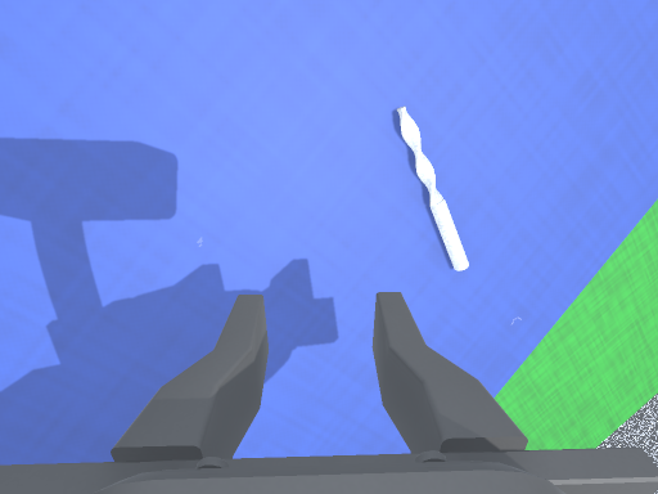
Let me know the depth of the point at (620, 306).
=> 22.3 cm
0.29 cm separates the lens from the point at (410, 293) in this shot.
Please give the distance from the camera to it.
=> Roughly 18.3 cm. The 0.29 cm figure must have the wrong number or unit.
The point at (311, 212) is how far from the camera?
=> 16.1 cm
